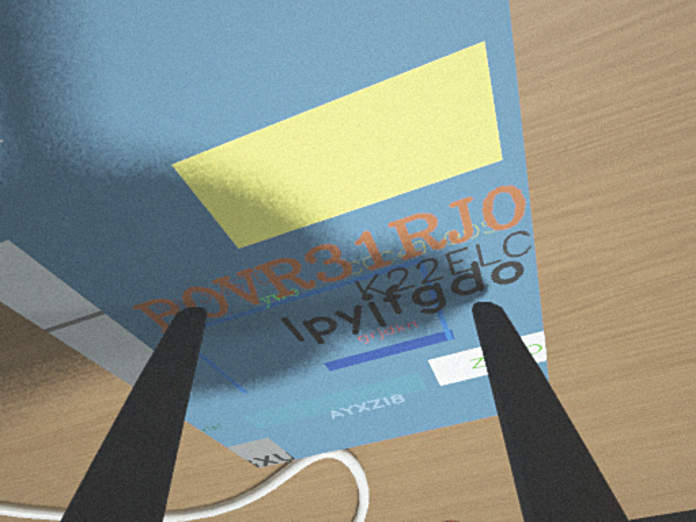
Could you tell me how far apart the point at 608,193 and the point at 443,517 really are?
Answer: 28 cm
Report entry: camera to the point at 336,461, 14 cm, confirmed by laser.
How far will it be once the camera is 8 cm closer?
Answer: 6 cm
